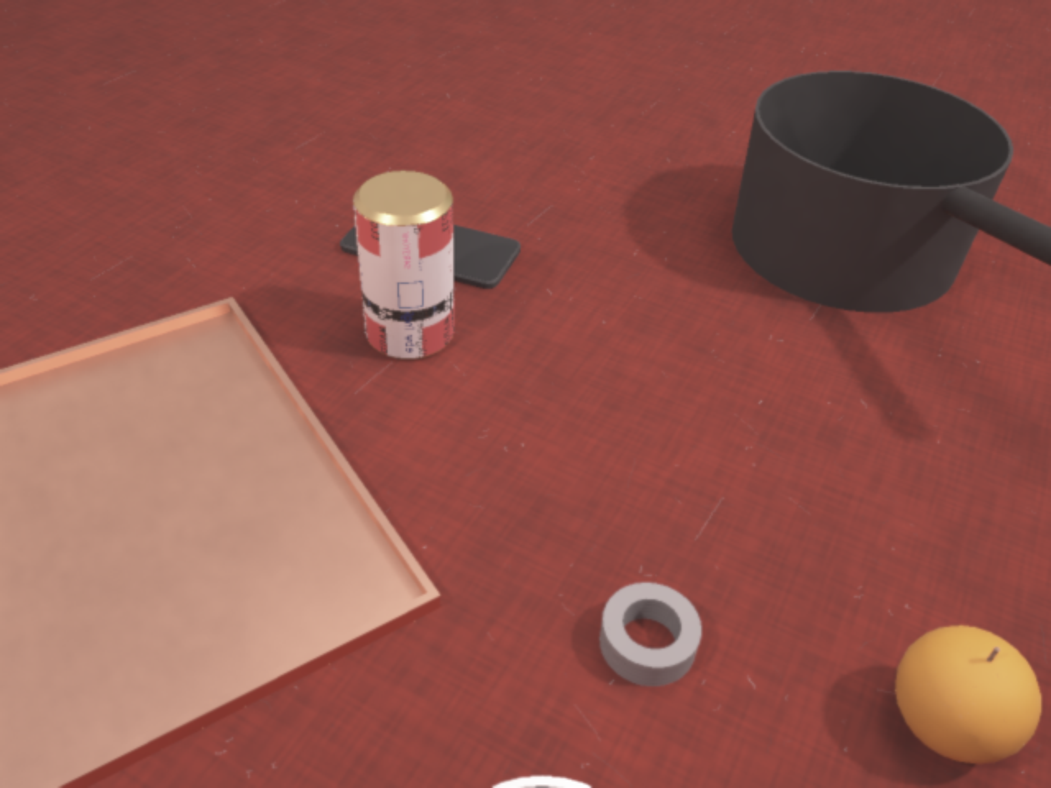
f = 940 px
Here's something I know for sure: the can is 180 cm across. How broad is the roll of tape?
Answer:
5.1 cm
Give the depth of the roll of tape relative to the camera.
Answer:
49.3 cm
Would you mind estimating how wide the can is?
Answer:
That 180 cm doesn't fit this picture. I'd estimate 6.3 cm.
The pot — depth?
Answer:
70.2 cm
